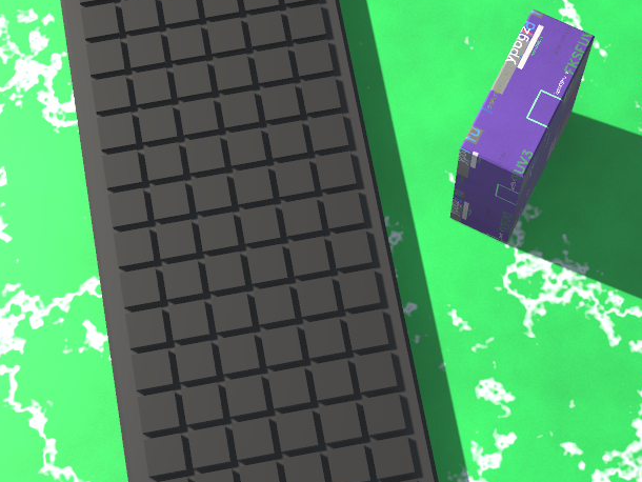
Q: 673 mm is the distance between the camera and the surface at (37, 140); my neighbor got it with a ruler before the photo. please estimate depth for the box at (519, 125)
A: ~583 mm
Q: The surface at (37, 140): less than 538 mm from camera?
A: no
